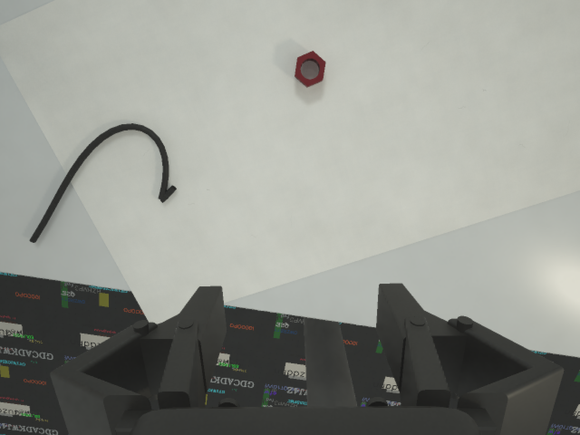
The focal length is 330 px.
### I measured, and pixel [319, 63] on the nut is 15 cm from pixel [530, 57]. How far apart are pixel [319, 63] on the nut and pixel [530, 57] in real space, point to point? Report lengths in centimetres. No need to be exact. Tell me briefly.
15 cm

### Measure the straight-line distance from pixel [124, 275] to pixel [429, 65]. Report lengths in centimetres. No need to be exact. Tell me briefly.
30 cm

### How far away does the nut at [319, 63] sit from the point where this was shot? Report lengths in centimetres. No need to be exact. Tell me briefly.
23 cm.

